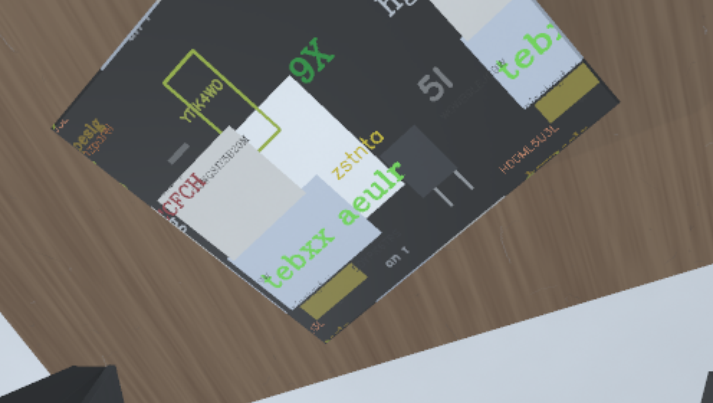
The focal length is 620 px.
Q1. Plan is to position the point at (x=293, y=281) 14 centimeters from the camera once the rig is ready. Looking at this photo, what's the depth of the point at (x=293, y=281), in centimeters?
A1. roughly 17.9 cm

